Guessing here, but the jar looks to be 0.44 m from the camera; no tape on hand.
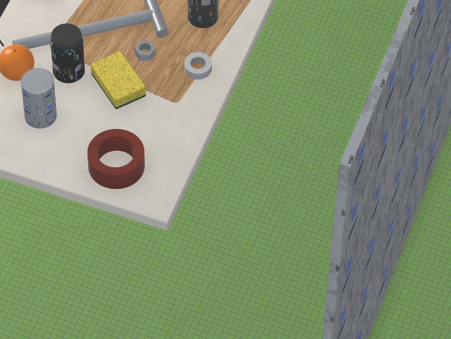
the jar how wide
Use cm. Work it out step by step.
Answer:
Depth ≈ 418.1 cm
Edge pixels: (51, 54), (83, 51)
Size in pixels = √((83 - 51)² + (54 - 51)²) = 32 px
Focal length ≈ 2060 px
Real size = depth · size in pixels / focal length = 418.1 · 32 / 2060 = 6.5 cm
